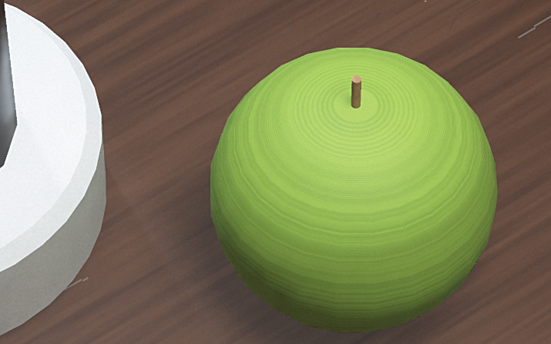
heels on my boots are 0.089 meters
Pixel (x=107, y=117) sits 0.83 meters from the camera.
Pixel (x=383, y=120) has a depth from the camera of 0.74 meters.
